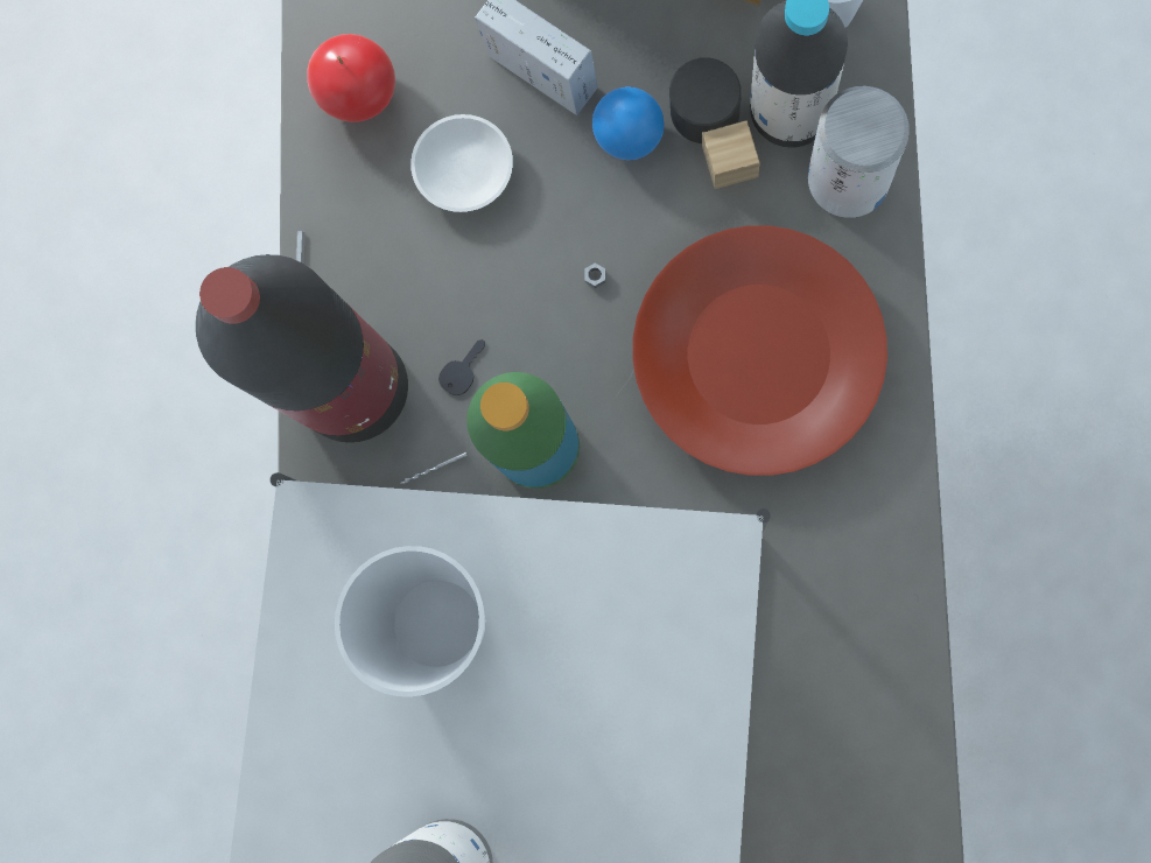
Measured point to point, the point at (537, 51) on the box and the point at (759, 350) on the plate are 0.286 m apart.
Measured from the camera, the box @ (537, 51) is 1.125 m away.
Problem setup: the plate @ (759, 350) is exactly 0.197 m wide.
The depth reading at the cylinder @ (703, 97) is 1.154 m.
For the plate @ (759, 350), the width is 0.197 m.
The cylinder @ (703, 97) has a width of 0.055 m.
